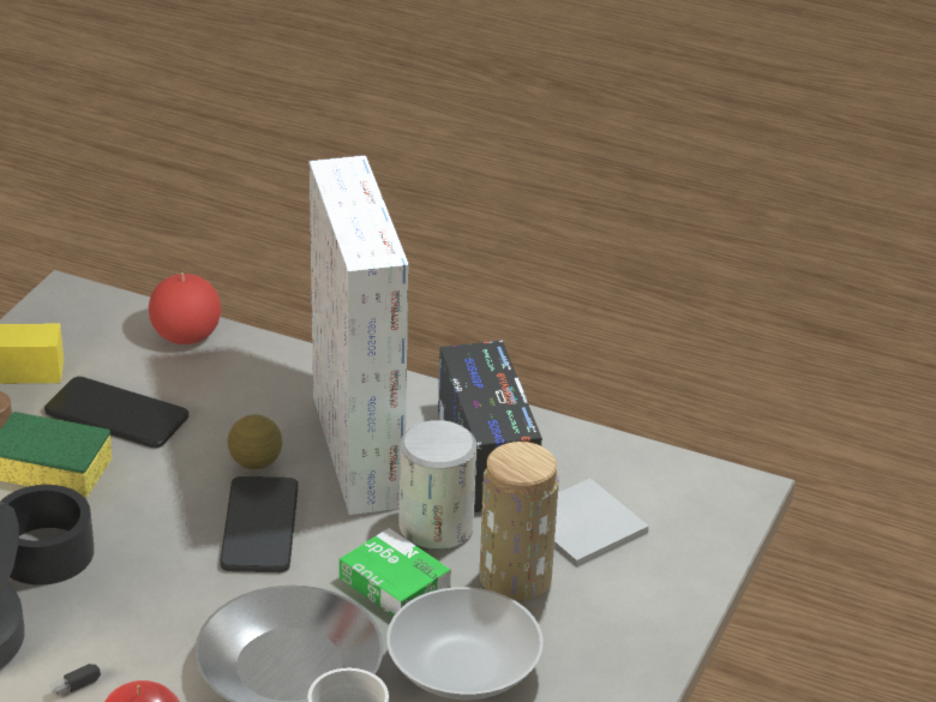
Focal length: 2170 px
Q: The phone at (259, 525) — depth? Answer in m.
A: 2.15 m
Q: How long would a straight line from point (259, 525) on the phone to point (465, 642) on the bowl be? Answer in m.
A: 0.26 m
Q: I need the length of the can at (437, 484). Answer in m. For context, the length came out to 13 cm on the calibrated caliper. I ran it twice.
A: 0.13 m
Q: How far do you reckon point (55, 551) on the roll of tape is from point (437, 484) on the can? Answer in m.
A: 0.38 m
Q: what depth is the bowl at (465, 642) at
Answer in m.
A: 2.08 m
